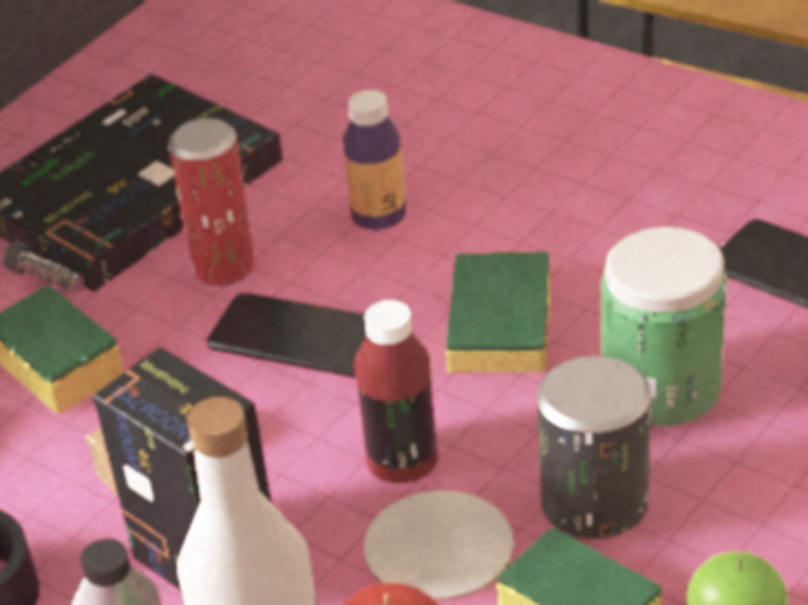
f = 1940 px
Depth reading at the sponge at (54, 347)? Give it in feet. 5
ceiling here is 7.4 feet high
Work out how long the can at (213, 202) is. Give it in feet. 0.5
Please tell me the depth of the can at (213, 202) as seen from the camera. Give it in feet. 5.1
